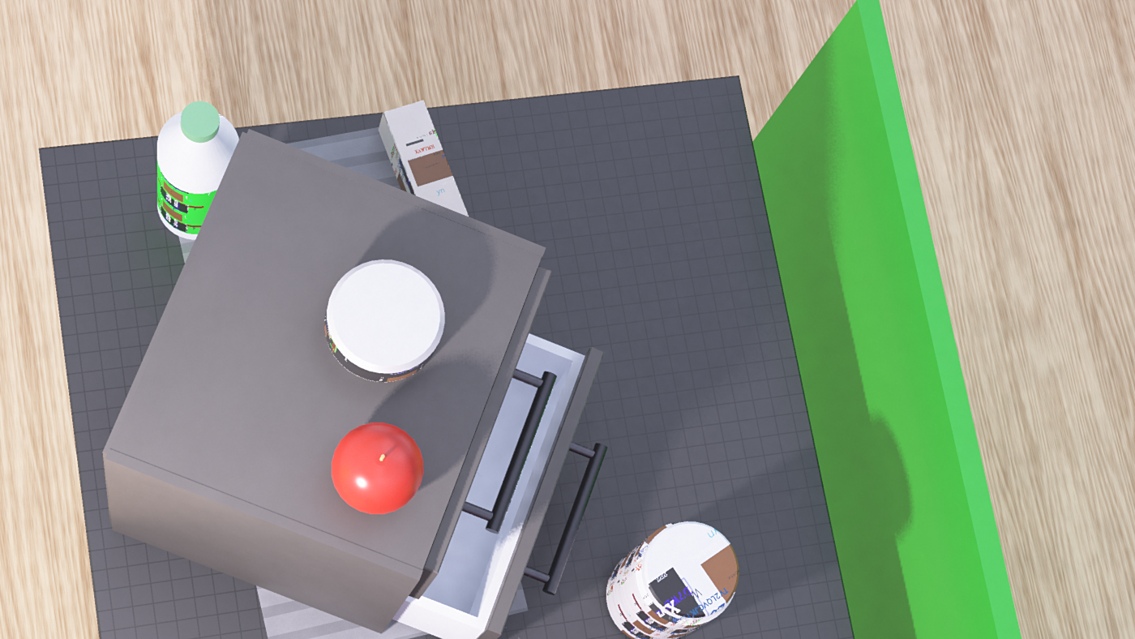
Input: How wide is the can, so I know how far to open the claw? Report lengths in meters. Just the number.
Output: 0.08
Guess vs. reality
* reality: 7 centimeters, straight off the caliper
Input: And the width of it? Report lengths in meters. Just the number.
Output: 0.07
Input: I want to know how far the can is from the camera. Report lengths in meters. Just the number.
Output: 1.33
